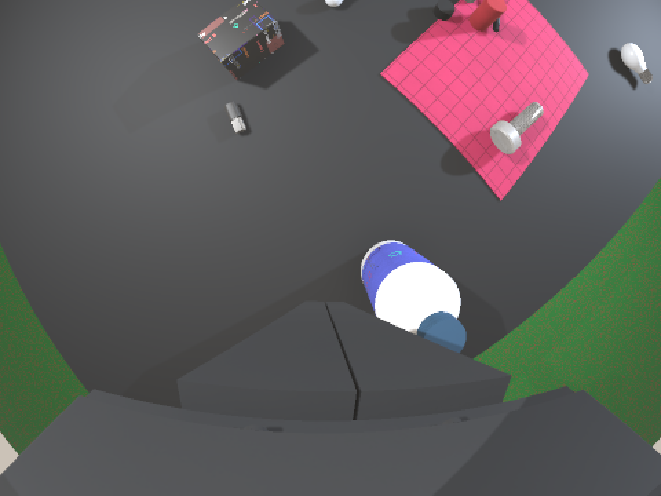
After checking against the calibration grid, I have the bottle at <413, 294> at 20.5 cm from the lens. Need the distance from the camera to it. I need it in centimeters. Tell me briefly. That's 20.5 cm.
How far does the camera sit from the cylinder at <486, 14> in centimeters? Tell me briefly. The camera is 25.1 cm from the cylinder at <486, 14>.
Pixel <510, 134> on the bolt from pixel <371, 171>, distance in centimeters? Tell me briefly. Straight line: 16.4 cm.
